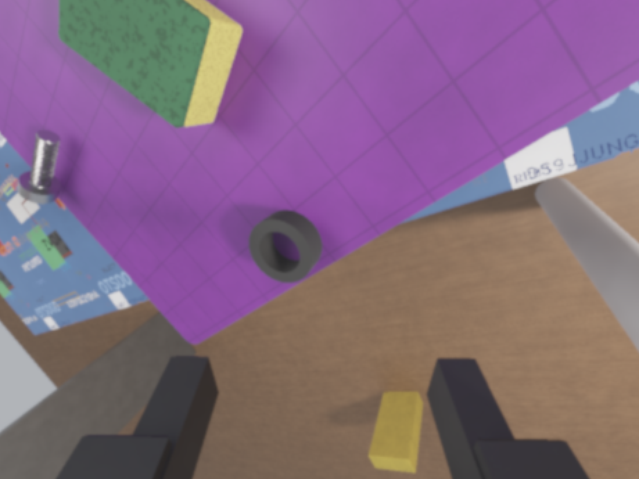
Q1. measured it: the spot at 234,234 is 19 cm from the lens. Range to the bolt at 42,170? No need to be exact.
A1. 21 cm

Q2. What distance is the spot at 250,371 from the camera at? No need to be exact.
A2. 145 cm

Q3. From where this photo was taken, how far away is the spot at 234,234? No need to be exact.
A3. 19 cm

